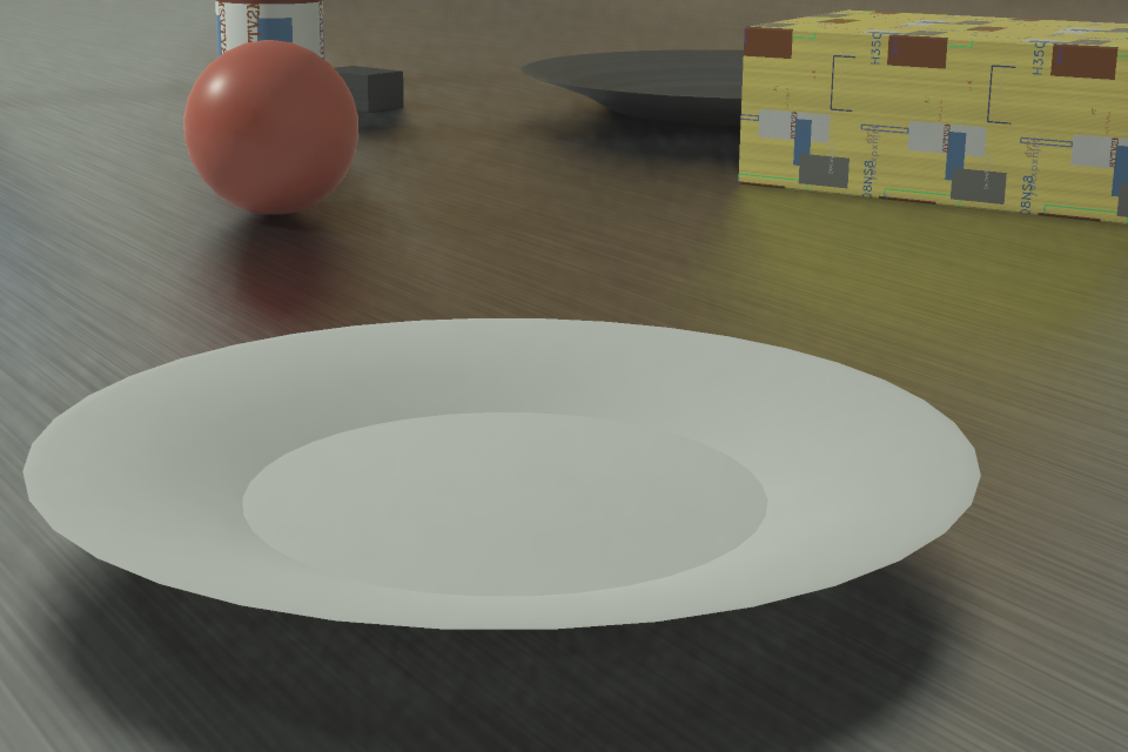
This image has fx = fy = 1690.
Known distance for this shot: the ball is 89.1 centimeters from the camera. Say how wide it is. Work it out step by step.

Depth = 89.1 cm (your figure)
Opposite edges: (185, 127), (357, 127)
Size in the image = 357 - 185 = 172 px
Real size = depth * size in the image / focal length = 89.1 * 172 / 1690 = 9.1 cm
